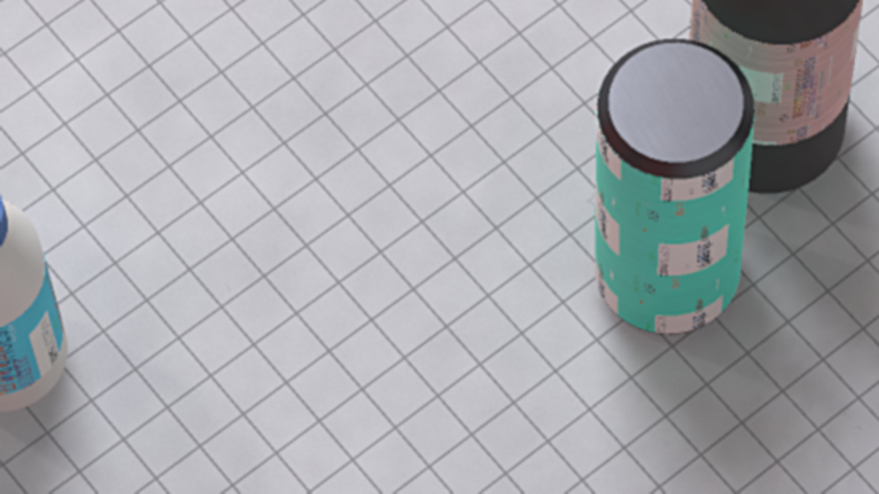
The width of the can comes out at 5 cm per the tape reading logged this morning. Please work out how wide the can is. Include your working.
Real size = 5.0 cm (given)
So the width is 5.0 cm.
